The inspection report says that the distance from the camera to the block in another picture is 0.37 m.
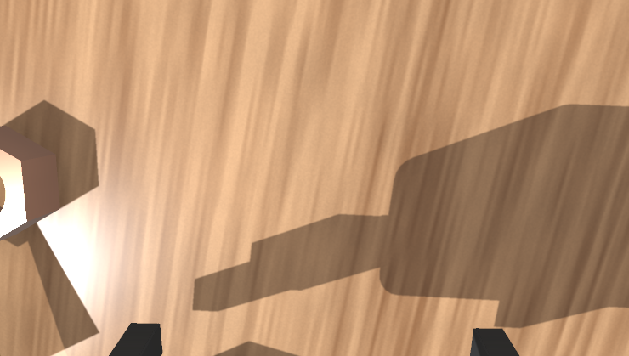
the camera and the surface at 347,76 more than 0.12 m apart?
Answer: yep
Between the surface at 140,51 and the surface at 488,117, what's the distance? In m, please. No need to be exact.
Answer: roughly 0.11 m
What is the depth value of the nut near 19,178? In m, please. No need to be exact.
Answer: It's 0.14 m away.
